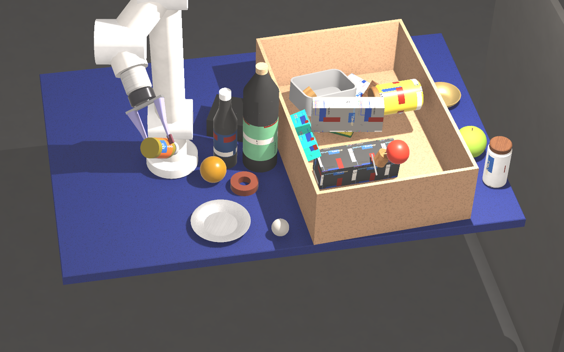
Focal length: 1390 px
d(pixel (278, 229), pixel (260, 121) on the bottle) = 0.3 m
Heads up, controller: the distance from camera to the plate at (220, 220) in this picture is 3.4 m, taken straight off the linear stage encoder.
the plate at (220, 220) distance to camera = 3.4 m
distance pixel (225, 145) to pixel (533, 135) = 0.9 m
